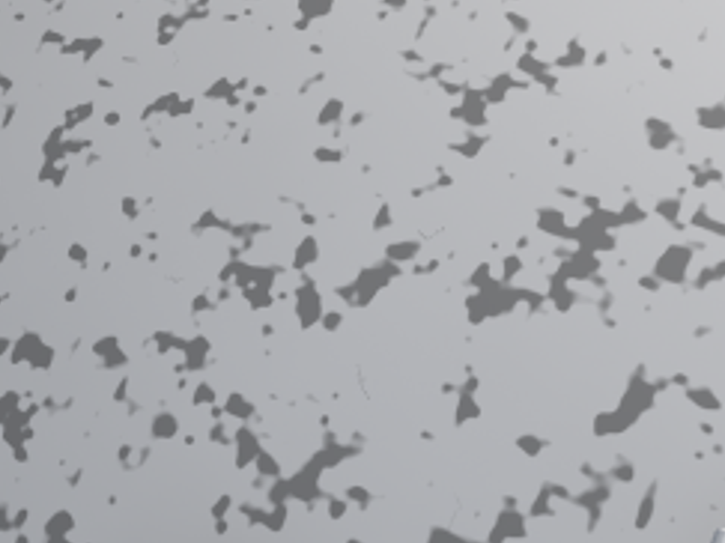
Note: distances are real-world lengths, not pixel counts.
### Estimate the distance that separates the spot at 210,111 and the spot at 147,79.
Around 2 cm.

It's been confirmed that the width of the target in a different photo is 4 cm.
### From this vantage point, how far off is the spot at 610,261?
Around 22.3 cm.

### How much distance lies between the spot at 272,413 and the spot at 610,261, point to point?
Around 7.4 cm.

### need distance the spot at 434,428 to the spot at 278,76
Around 9 cm.

